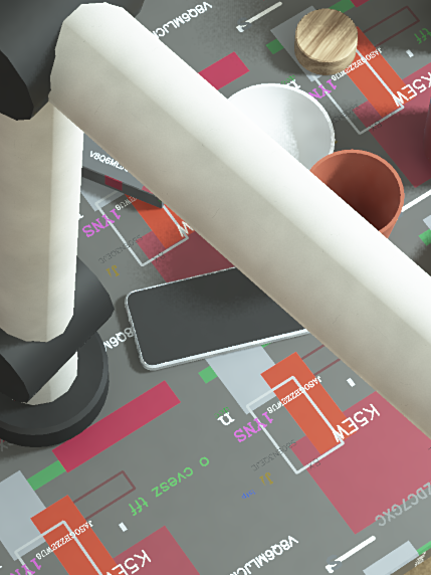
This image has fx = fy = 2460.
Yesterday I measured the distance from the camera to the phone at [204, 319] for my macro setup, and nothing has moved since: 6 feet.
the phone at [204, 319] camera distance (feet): 6
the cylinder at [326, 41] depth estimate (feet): 6
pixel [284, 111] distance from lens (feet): 6
